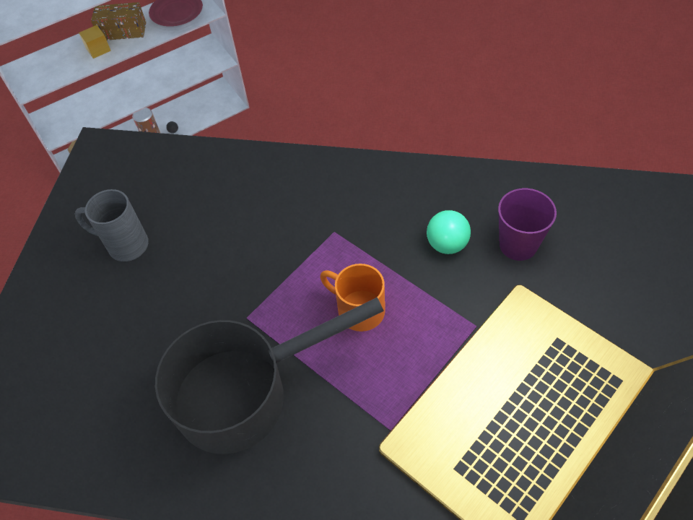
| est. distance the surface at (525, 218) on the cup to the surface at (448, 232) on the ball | 0.144 m. |
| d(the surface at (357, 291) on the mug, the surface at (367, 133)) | 1.29 m. |
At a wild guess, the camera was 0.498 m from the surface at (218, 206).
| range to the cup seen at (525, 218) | 1.158 m. |
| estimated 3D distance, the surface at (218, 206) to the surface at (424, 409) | 0.526 m. |
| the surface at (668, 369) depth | 0.973 m. |
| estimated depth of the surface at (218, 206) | 1.253 m. |
